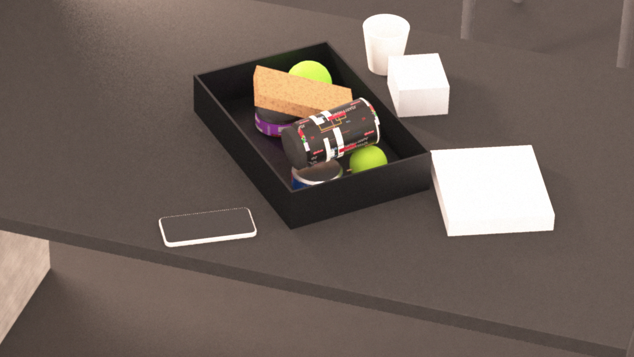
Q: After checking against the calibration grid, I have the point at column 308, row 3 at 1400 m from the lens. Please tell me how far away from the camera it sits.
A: Roughly 5.85 m. The 1400 m figure must have the wrong number or unit.
